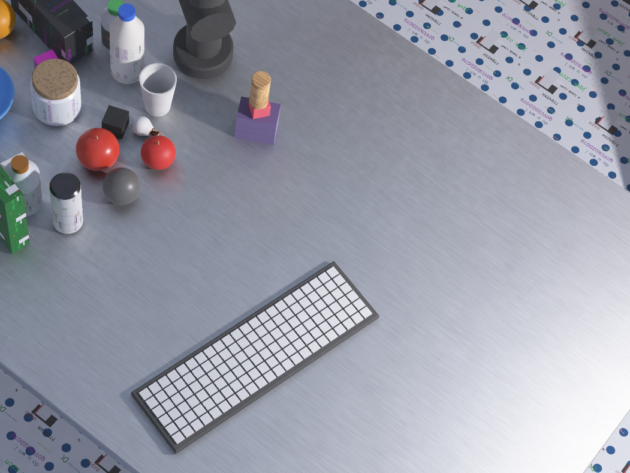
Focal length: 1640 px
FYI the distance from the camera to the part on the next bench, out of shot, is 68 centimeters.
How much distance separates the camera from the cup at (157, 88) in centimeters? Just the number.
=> 302
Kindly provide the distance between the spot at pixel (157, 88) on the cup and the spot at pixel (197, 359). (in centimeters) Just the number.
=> 54
